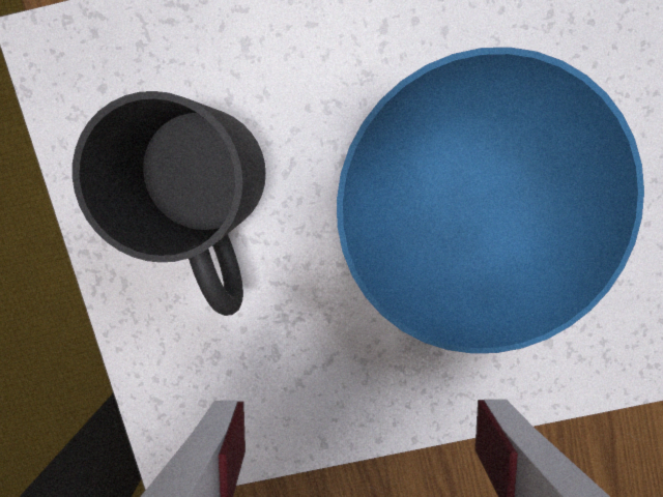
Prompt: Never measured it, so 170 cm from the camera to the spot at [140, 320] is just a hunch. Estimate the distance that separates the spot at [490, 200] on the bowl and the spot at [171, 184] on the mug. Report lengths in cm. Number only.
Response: 17.7

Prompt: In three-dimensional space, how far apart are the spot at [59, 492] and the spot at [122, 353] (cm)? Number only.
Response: 24.3

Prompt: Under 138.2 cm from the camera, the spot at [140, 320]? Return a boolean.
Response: True

